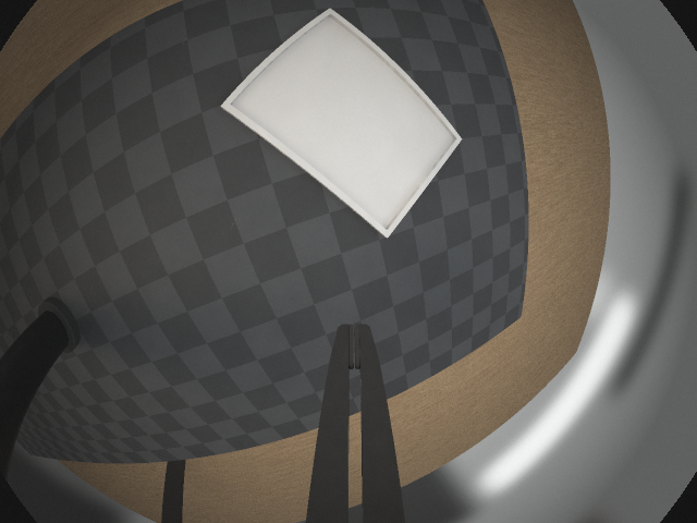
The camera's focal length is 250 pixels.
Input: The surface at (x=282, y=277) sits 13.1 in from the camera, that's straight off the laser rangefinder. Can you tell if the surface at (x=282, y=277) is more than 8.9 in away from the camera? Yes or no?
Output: Yes
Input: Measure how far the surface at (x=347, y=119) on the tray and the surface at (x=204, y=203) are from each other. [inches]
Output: 8.2 in
